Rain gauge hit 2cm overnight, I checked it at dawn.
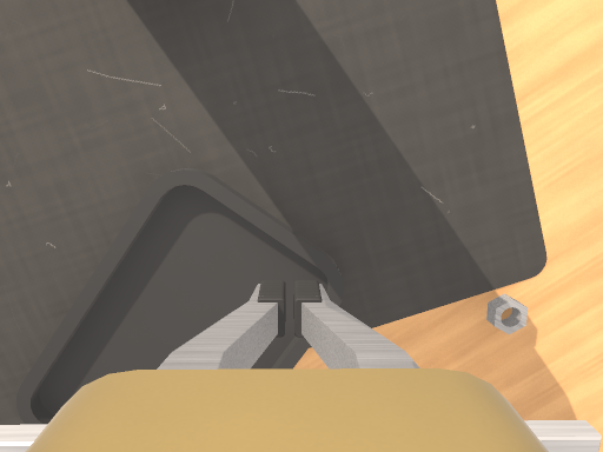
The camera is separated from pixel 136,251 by 20cm.
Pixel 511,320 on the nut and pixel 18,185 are 24cm apart.
